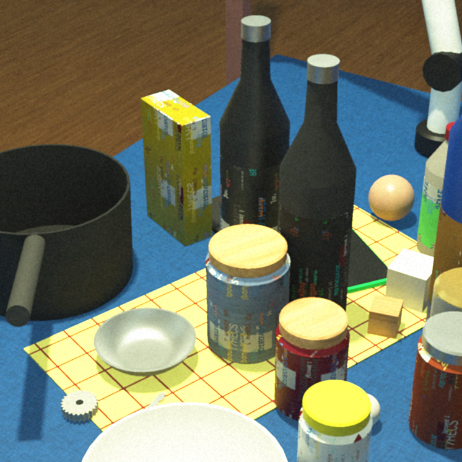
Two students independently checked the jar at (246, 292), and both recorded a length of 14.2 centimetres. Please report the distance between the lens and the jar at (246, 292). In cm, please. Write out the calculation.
Physical size ≈ 14.2 cm (from the question)
Edges: (248, 224), (248, 363)
Apparent size = 363 - 224 = 139 px
Focal length ≈ 1030 px
Depth = focal length · physical size / apparent size = 1030 · 14.2 / 139 = 105.2 cm
